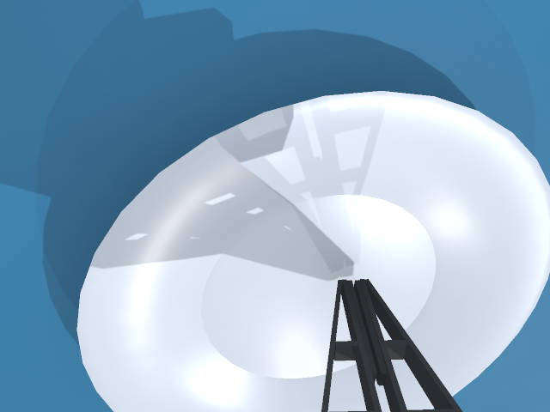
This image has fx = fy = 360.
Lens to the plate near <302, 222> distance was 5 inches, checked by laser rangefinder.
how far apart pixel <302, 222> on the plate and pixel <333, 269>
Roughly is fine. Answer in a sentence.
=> I get 1 inch.
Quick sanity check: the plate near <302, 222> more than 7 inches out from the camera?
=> No.
